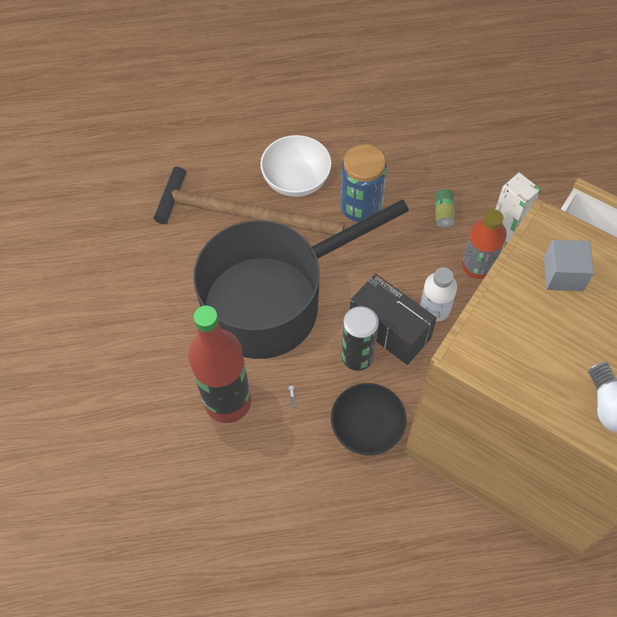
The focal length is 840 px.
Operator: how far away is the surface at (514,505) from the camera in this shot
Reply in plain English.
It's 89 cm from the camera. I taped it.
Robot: In camera coordinates, the surface at (514,505) has a depth of 89 cm.
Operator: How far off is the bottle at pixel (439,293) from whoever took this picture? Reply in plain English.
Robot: In camera coordinates, the bottle at pixel (439,293) has a depth of 99 cm.
